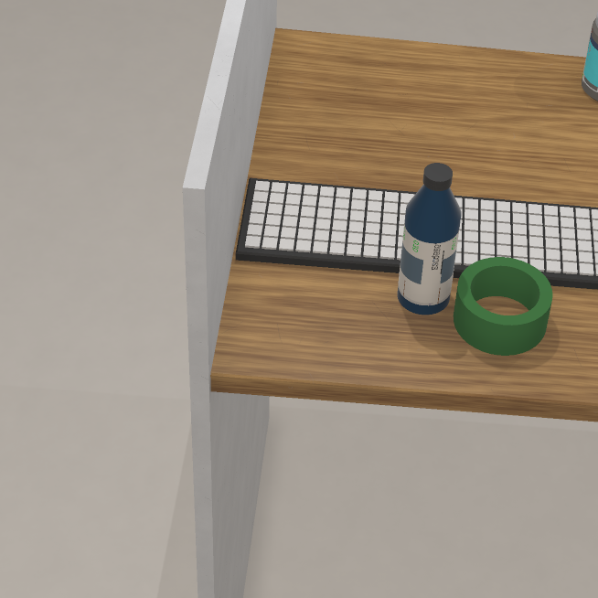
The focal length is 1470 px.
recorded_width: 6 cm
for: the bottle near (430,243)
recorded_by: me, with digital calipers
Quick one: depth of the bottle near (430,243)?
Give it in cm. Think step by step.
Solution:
Physical size ≈ 6.0 cm (as stated)
Endpoints: (403, 235), (457, 242)
Size in the image = √((457 − 403)² + (242 − 235)²) = 54 px
Depth = focal length × physical size / size in the image = 1470 × 6.0 / 54 = 163.3 cm
